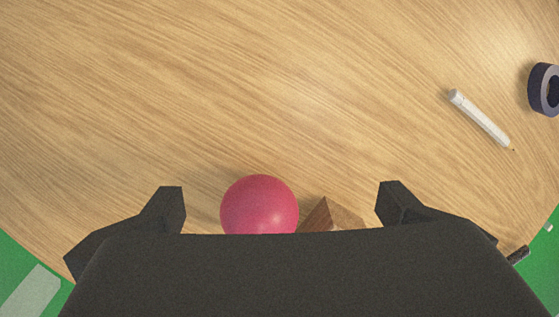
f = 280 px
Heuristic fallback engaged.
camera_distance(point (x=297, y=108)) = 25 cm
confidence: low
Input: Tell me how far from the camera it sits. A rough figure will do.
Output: 20 cm.
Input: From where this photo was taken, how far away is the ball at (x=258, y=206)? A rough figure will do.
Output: 17 cm.
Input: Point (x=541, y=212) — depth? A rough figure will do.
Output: 24 cm.
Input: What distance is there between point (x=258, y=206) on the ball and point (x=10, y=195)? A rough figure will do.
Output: 32 cm.
